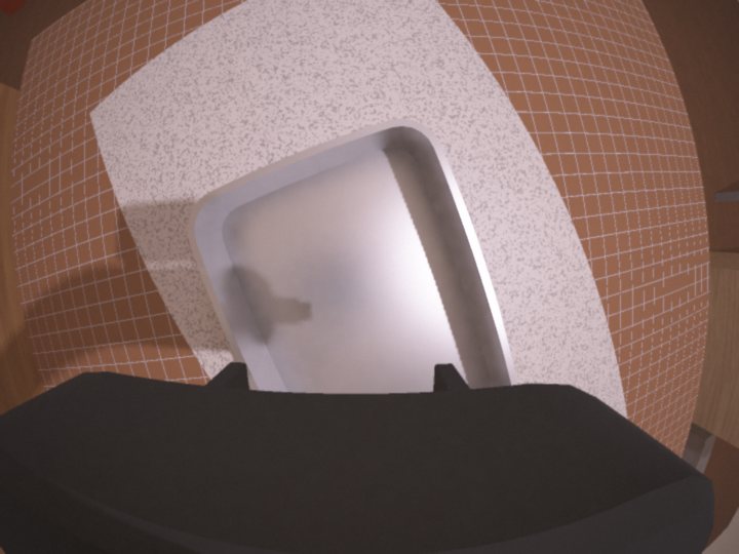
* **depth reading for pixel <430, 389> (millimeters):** 249
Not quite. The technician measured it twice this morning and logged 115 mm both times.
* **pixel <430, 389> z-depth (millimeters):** 115
